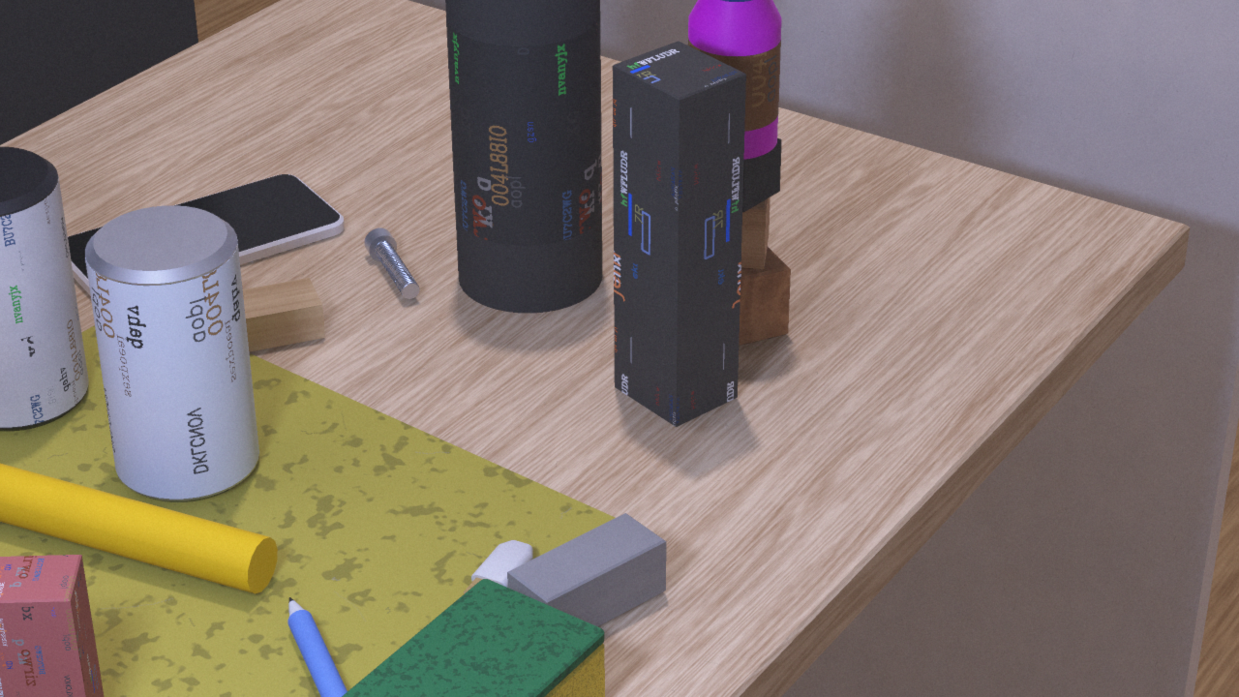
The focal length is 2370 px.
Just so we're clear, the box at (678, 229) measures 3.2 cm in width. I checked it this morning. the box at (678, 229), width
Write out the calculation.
Real size = 3.2 cm (your figure)
There's nothing to calculate: the width is 3.2 cm.
